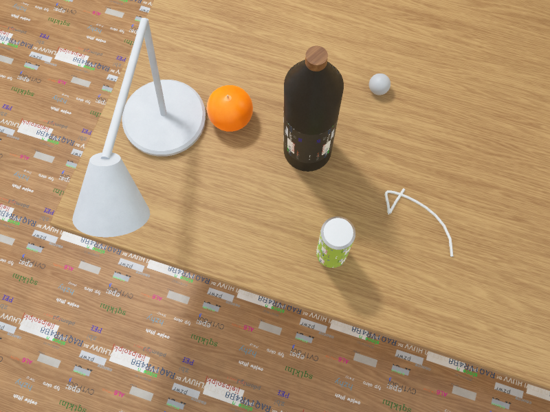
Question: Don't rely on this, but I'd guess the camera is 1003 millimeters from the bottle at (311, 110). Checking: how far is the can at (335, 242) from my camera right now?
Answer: about 910 millimeters

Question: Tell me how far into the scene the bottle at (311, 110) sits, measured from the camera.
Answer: about 869 millimeters

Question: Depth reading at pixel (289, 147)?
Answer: about 1031 millimeters

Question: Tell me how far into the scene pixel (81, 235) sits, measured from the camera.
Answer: about 1074 millimeters

